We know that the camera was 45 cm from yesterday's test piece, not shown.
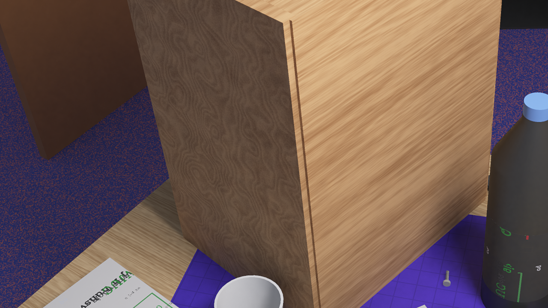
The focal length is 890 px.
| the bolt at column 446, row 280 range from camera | 114.3 cm |
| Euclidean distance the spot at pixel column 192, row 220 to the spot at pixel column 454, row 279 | 35.7 cm |
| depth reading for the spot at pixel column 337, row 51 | 87.3 cm |
